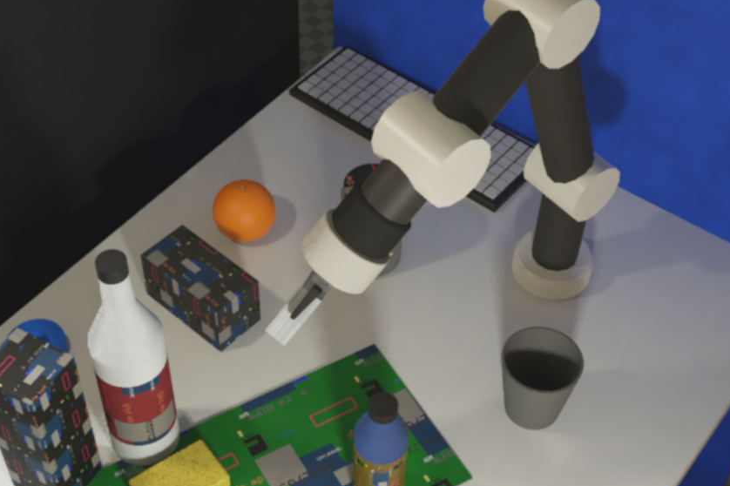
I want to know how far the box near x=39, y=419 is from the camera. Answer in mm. approximately 1181mm
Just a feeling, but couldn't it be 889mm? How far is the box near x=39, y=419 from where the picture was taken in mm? approximately 1181mm
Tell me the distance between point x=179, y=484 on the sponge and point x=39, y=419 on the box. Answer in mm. approximately 190mm
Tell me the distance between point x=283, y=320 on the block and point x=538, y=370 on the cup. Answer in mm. approximately 366mm
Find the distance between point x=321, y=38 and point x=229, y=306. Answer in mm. approximately 1928mm
